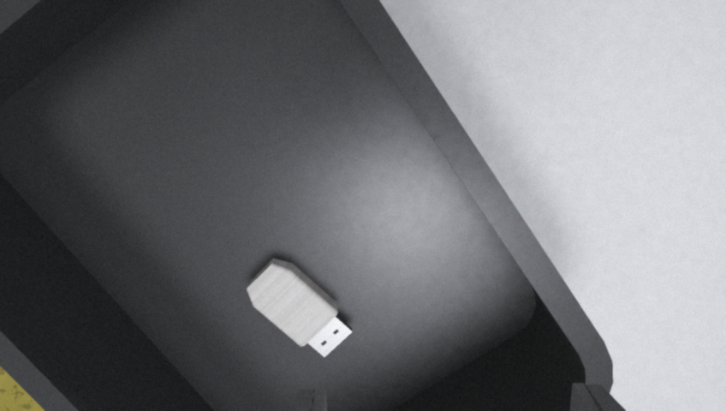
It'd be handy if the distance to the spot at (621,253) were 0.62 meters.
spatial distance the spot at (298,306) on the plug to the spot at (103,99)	0.093 meters.
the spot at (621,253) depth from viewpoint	0.212 meters.
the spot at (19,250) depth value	0.186 meters.
